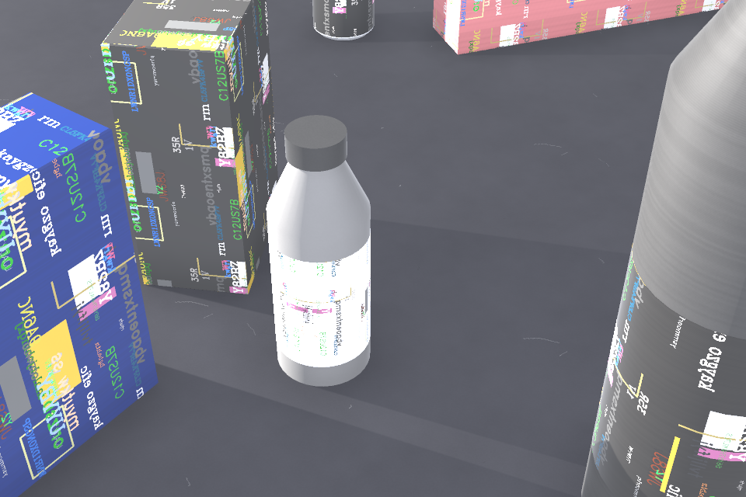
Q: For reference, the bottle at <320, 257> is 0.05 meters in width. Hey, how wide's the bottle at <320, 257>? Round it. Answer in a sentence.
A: In reality, the bottle at <320, 257> is 0.05 meters wide.
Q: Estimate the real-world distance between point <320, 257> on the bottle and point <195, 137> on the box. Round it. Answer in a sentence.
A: The vector from point <320, 257> on the bottle to point <195, 137> on the box has a length of 0.1 meters.
